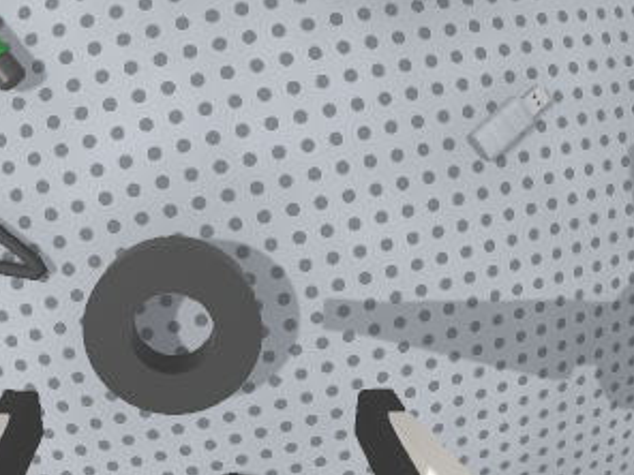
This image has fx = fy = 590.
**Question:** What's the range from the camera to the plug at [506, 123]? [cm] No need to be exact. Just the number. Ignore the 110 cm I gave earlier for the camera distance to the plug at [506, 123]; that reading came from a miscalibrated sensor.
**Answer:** 23

